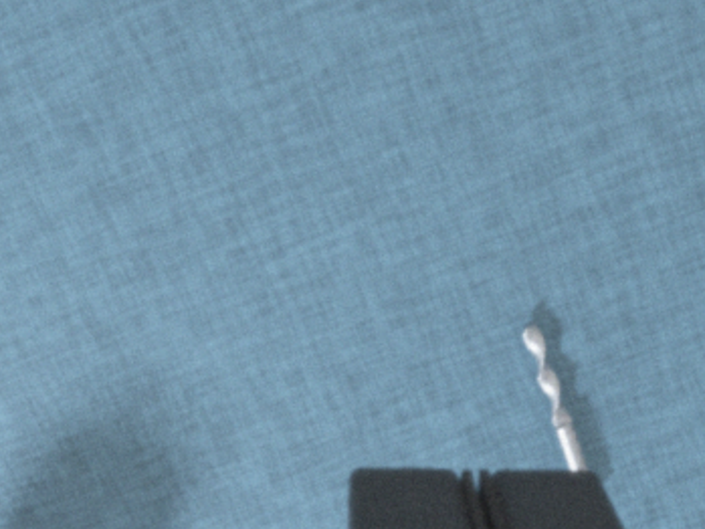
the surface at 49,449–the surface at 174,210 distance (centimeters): 8.1
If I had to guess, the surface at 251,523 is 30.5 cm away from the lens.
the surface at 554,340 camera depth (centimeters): 26.9
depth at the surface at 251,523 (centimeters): 28.2
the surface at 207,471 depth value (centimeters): 27.7
